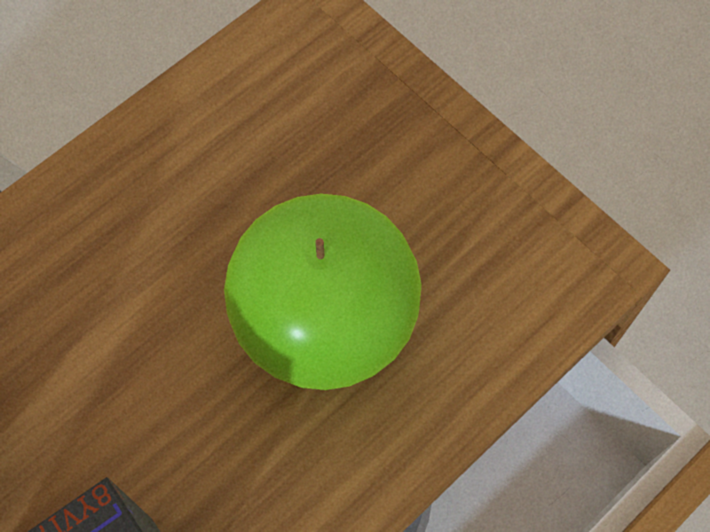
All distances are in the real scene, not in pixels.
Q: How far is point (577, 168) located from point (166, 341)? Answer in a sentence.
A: Taking depth into account, point (577, 168) and point (166, 341) are 141.7 centimeters apart.
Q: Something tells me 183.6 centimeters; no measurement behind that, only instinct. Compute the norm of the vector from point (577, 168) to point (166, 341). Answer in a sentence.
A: As the crow flies, point (577, 168) to point (166, 341) is 141.7 centimeters.
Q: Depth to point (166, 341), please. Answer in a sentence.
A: The z-distance from the camera to point (166, 341) is 37 centimeters.
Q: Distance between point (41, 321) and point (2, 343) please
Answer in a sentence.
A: Going straight from point (41, 321) to point (2, 343) covers 1.5 centimeters.
